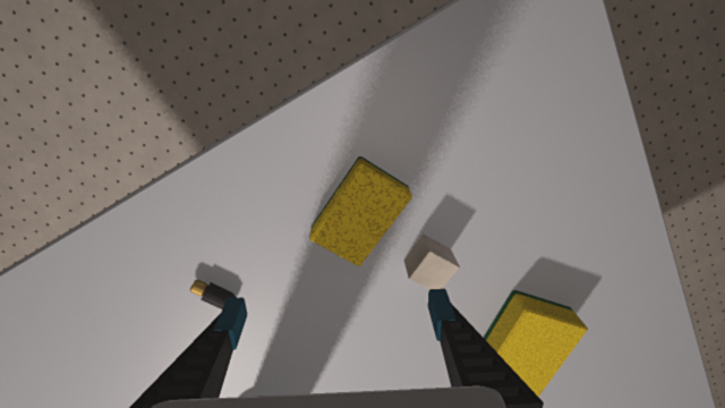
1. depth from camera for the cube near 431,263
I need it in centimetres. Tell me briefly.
36.1 cm.
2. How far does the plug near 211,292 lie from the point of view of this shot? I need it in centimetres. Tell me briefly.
Depth: 38.4 cm.
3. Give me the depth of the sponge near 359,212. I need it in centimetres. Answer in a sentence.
It's 34.8 cm away.
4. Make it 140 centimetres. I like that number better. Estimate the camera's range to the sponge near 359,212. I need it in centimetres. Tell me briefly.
Depth: 34.8 cm.
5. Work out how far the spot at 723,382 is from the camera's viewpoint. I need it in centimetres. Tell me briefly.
Depth: 157.1 cm.
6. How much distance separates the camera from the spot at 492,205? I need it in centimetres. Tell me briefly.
Around 37.9 cm.
